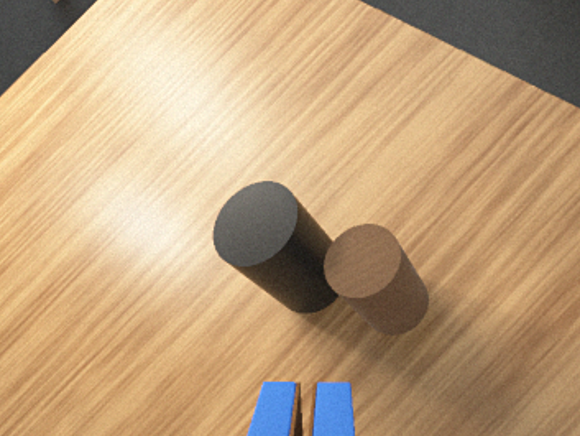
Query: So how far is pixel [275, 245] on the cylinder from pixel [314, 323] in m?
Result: 0.072 metres.
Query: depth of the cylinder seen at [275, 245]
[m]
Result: 0.259 metres.
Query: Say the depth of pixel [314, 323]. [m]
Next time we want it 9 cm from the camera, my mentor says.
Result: 0.307 metres.
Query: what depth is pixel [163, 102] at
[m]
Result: 0.48 metres.
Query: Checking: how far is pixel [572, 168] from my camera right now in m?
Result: 0.281 metres.
